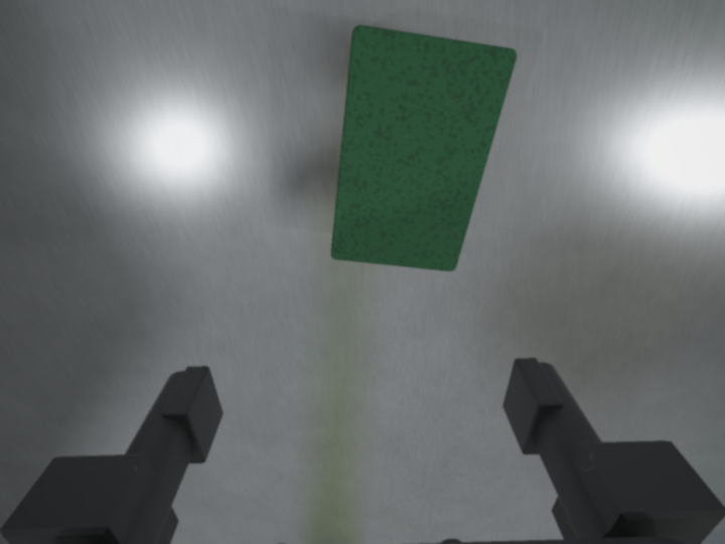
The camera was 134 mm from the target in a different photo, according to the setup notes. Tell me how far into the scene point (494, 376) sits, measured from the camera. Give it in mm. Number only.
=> 292
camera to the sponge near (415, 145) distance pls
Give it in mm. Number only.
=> 171
